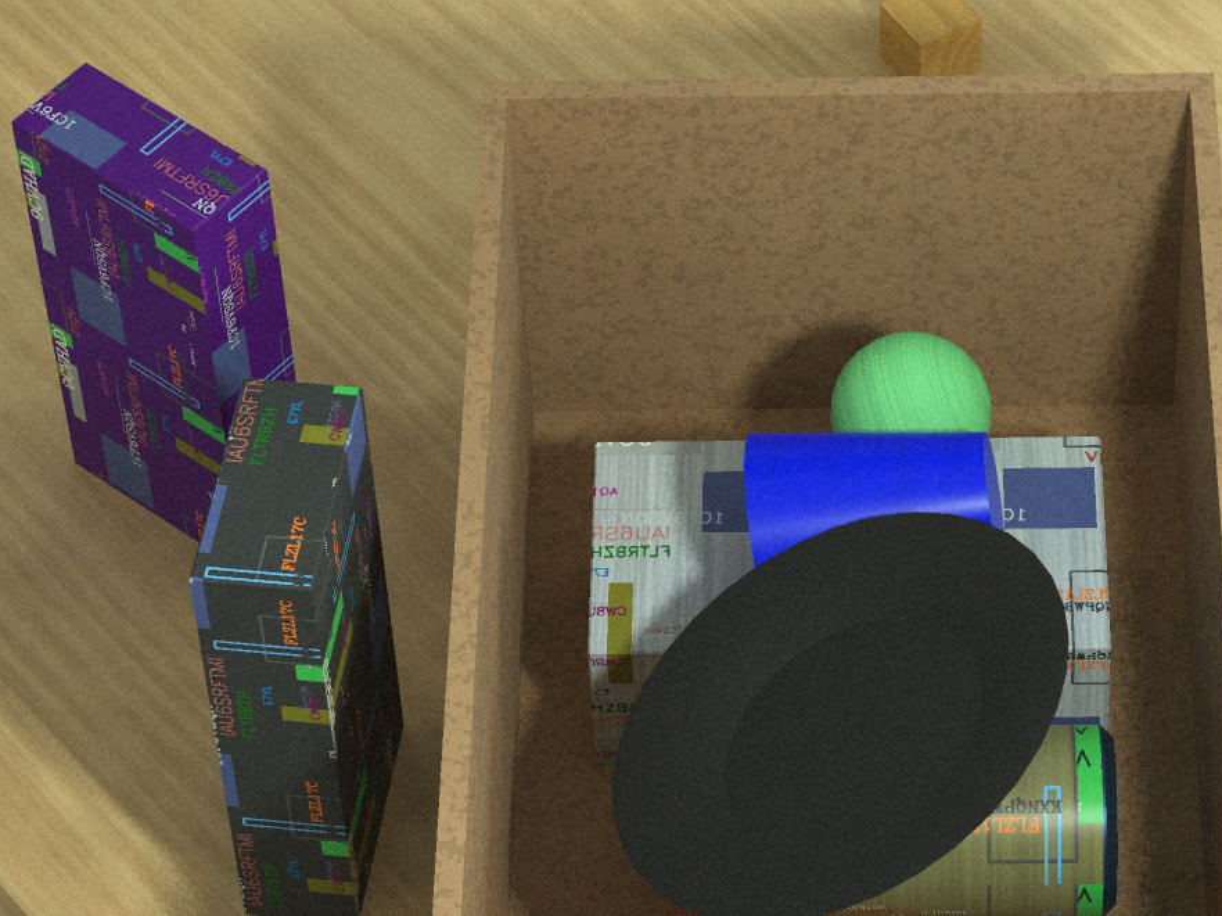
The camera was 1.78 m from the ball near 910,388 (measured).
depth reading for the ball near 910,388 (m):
1.78
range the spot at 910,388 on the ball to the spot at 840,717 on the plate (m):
0.15
